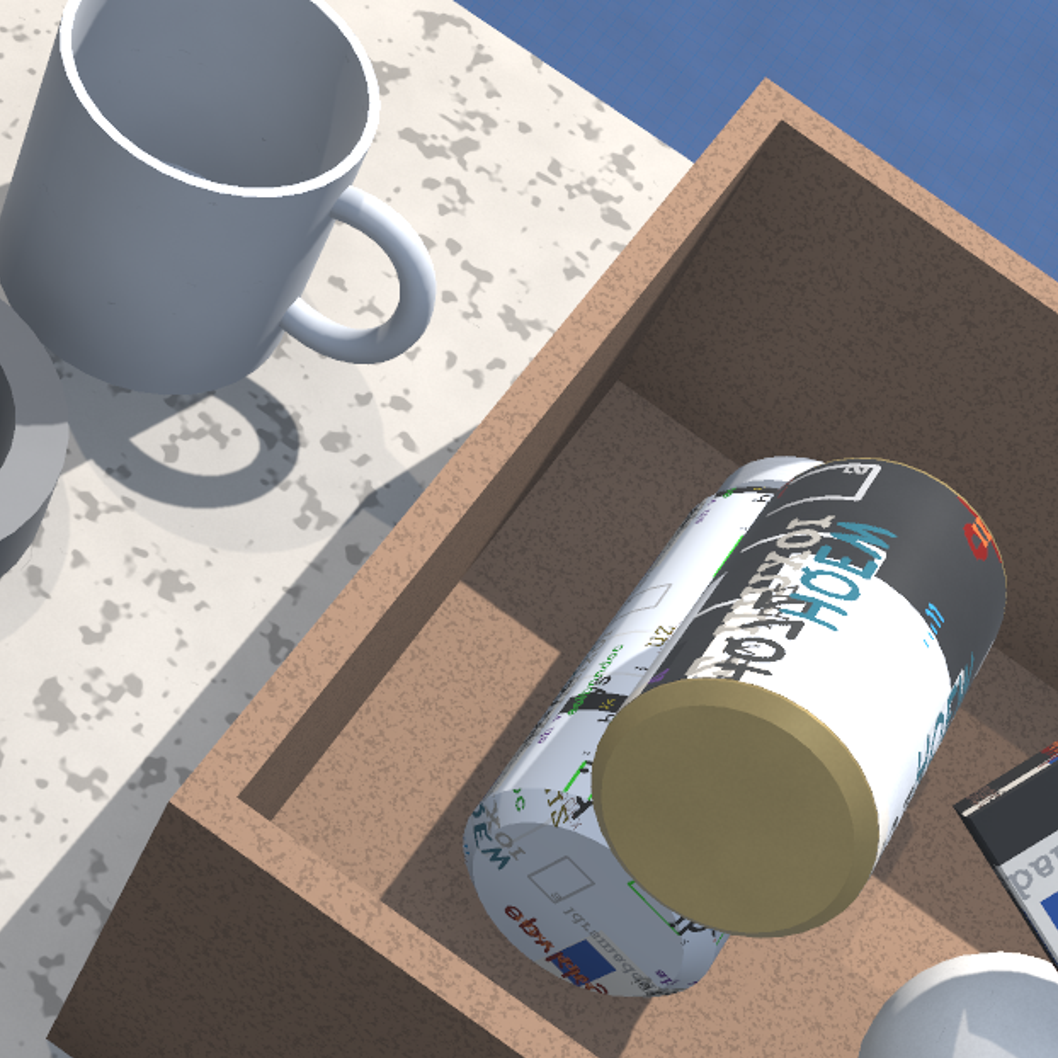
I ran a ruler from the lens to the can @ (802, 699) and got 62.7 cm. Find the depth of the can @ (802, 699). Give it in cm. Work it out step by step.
Distance ≈ 62.7 cm (given)
There's nothing to calculate: the depth is 62.7 cm.
